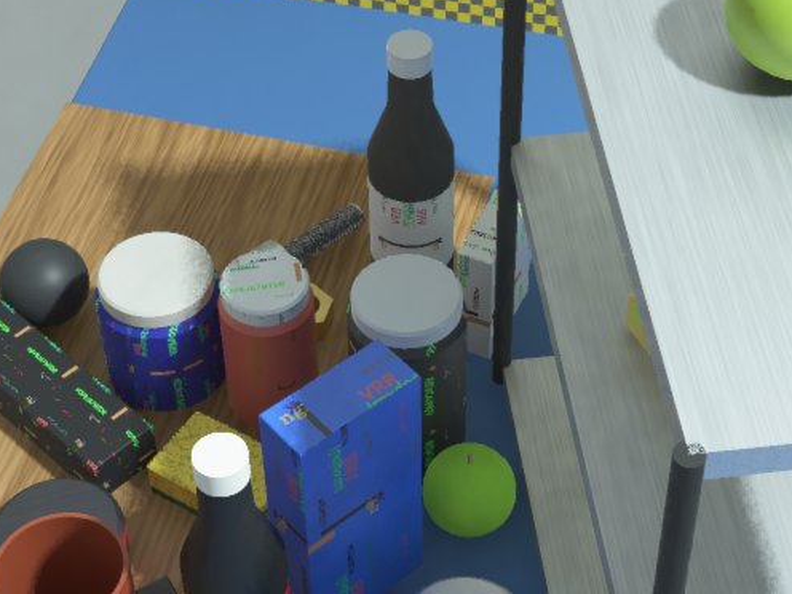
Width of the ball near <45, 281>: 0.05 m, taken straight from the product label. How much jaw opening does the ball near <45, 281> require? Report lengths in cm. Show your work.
Real size ≈ 5.0 cm (your figure)
So the width is 5.0 cm.
